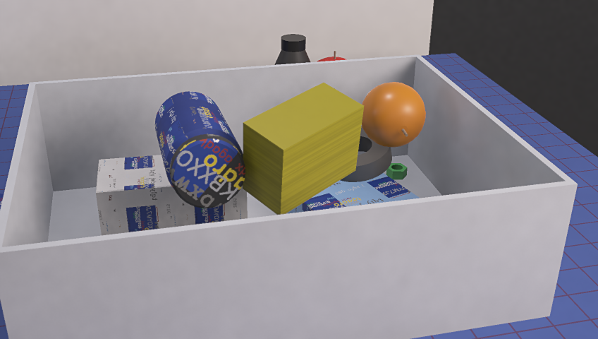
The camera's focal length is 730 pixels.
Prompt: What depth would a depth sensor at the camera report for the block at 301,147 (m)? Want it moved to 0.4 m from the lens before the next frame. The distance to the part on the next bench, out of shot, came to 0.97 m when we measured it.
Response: Depth: 0.53 m.

